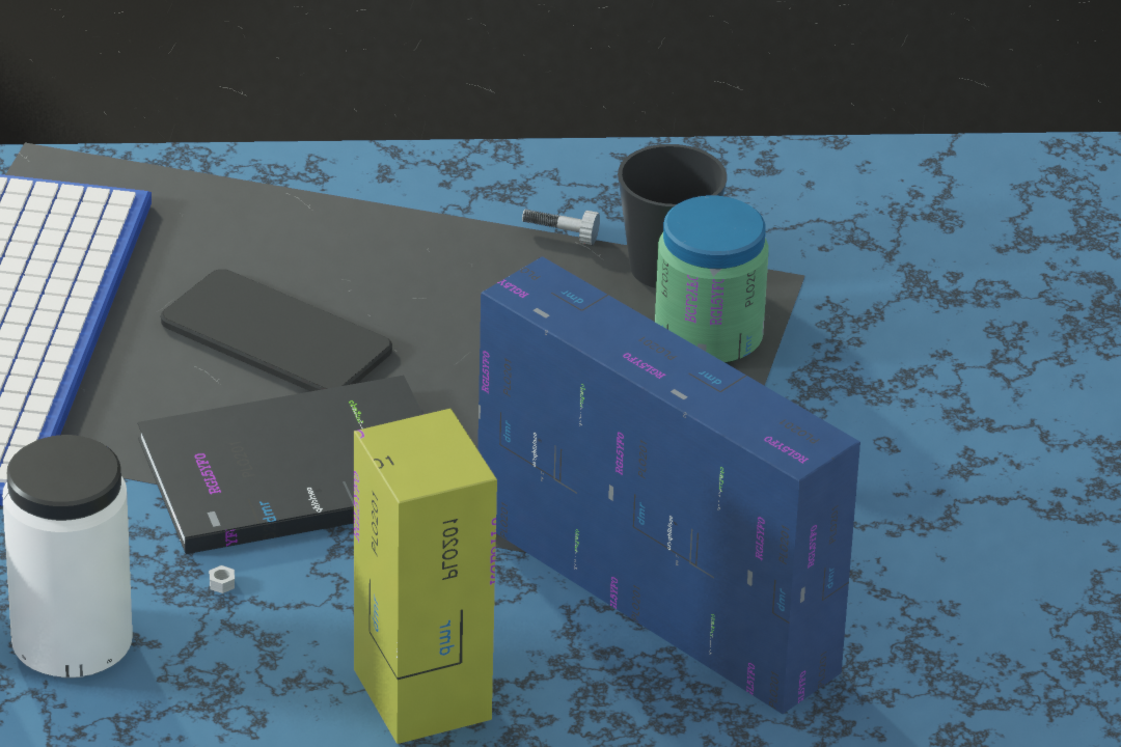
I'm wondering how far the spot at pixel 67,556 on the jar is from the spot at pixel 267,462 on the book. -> ~0.26 metres
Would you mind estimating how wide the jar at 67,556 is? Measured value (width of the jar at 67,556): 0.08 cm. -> Roughly 0.08 metres. The 0.08 cm figure must have the wrong number or unit.
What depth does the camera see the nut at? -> 3.04 metres.
